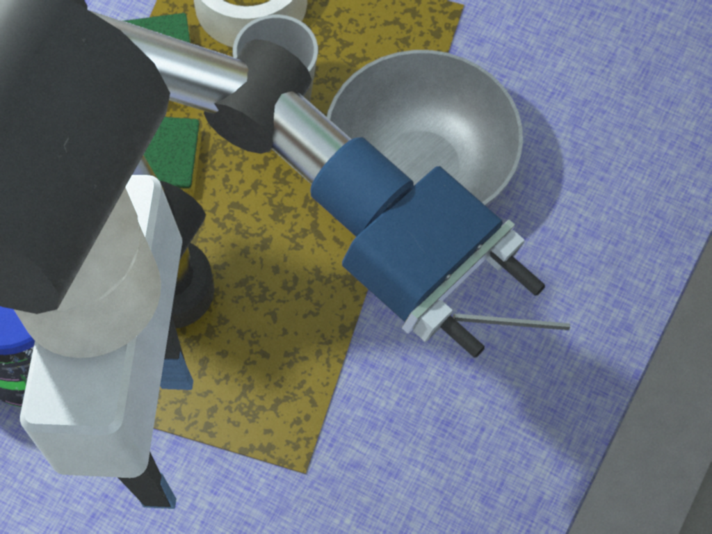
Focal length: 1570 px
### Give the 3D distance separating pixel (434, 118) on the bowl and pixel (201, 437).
around 34.3 centimetres

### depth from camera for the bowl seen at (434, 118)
around 135 centimetres

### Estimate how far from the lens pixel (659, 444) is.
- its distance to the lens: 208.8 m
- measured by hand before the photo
That 208.8 m doesn't fit this picture. I'd estimate 208.8 centimetres.

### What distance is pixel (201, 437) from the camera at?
around 123.3 centimetres

